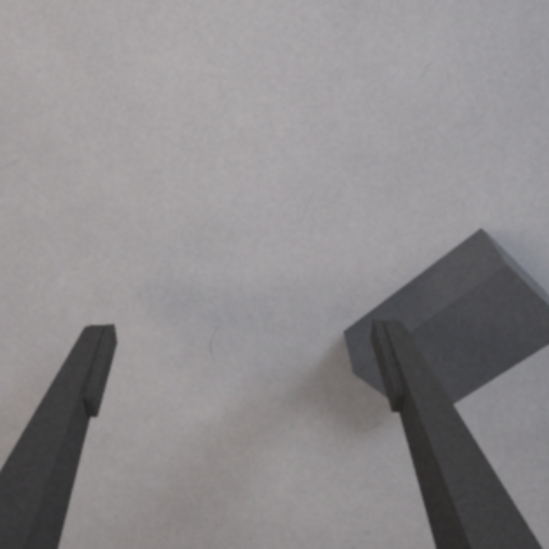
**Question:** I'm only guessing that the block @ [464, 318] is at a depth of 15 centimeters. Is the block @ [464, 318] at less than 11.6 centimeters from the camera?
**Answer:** nope

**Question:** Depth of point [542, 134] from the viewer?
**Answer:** around 13.5 centimeters

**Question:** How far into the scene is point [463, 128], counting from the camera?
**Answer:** around 13.3 centimeters

